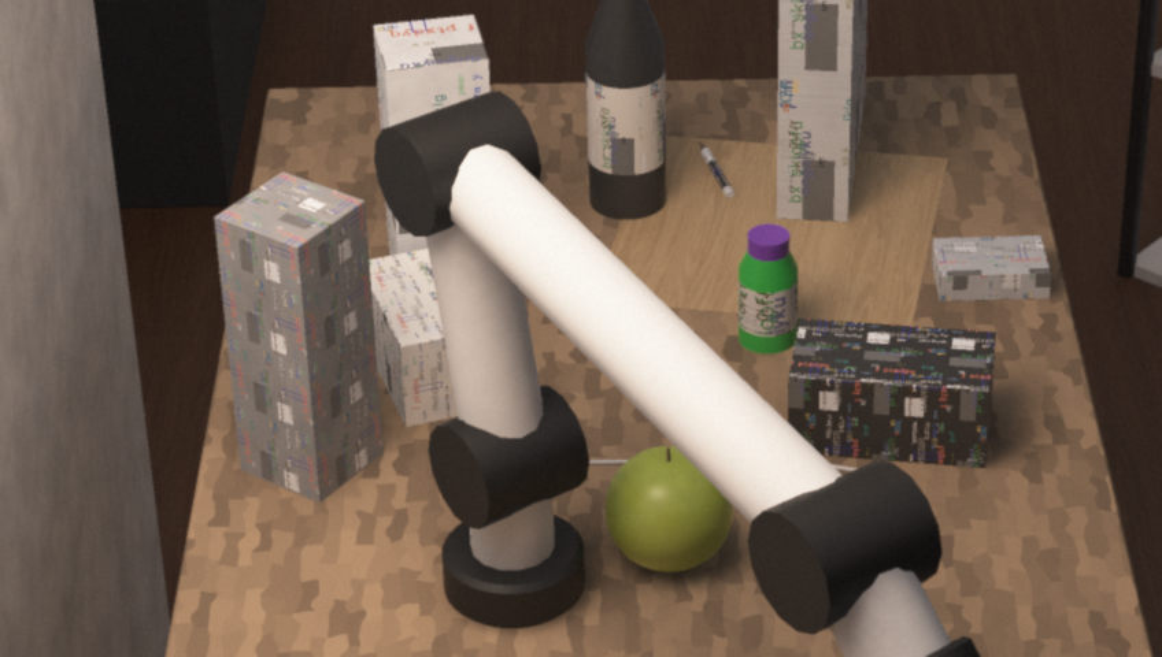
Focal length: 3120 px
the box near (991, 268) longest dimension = 0.3 feet
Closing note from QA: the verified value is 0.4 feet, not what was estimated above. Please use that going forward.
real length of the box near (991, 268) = 0.4 feet
